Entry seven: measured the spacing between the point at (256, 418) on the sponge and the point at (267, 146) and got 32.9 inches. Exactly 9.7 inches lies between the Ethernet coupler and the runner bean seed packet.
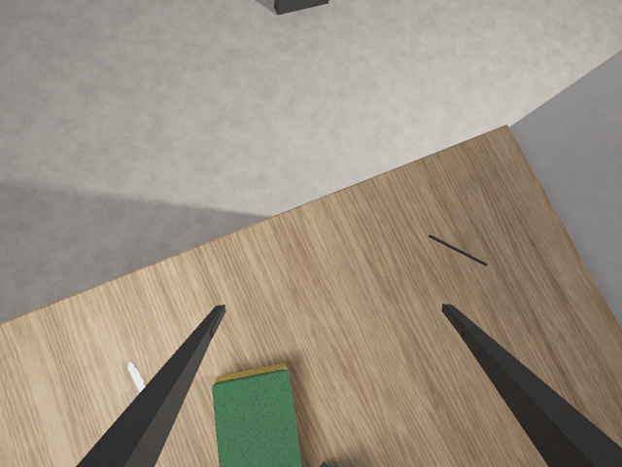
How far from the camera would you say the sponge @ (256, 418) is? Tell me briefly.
It's 8.3 inches away.
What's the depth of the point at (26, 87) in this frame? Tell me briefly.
The depth is 34.2 inches.
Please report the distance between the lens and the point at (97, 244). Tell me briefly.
The depth is 32.3 inches.
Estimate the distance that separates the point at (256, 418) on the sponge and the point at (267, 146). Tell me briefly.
No need to estimate: it's 32.9 inches.
